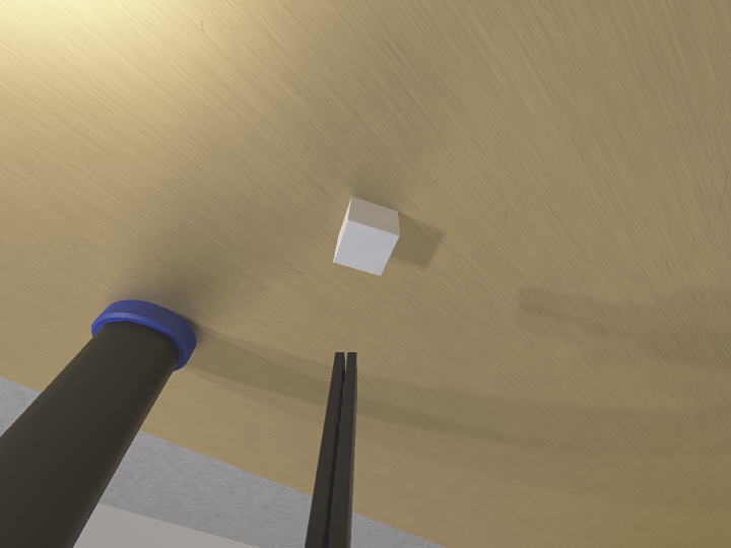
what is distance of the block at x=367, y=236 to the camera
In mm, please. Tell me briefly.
The block at x=367, y=236 sits about 213 millimeters away.
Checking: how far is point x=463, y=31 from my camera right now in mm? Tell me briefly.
Approximately 174 millimeters.
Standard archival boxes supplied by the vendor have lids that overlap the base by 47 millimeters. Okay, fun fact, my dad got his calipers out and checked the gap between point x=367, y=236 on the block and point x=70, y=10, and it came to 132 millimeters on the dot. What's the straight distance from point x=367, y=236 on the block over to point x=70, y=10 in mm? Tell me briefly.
I get 132 millimeters.
